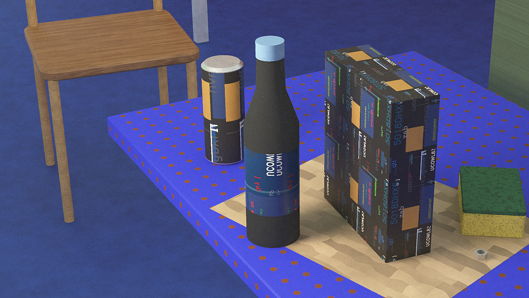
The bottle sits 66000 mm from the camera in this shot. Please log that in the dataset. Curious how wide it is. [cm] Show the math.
66000 mm can't be right, so I'll go by the picture.
Depth ≈ 108.0 cm
Opposite edges: (244, 142), (299, 141)
Span in the image = sqrt((299 - 244)^2 + (142 - 141)^2) = 55 px
Focal length ≈ 1020 px
Actual span = depth * span in the image / focal length = 108.0 * 55 / 1020 = 5.8 cm
